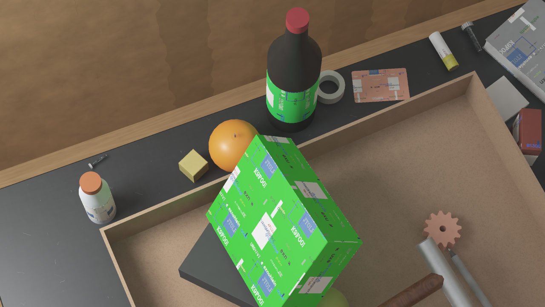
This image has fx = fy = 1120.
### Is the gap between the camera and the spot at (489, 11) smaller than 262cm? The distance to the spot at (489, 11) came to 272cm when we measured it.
No

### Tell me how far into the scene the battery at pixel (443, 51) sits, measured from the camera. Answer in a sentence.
It's 191cm away.

